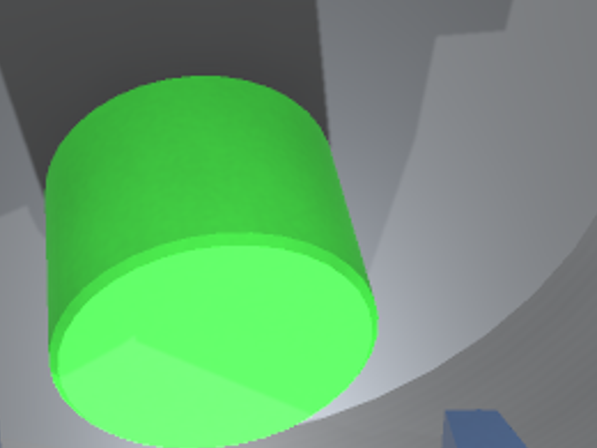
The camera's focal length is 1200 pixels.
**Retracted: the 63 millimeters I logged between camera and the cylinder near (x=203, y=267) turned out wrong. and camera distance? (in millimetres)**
93 millimeters

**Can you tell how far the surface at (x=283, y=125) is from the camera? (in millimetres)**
104 millimeters

